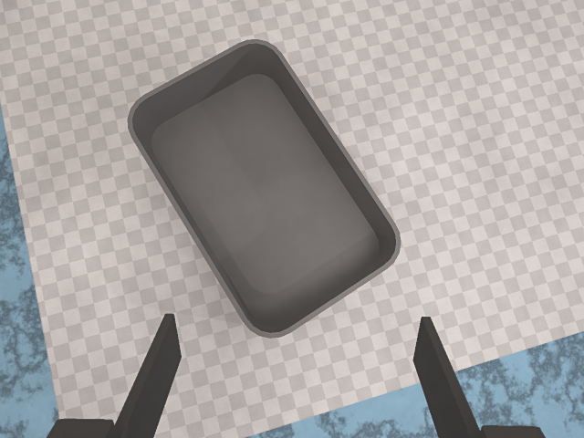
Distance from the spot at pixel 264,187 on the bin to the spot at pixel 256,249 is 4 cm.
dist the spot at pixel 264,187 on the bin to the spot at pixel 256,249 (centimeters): 4
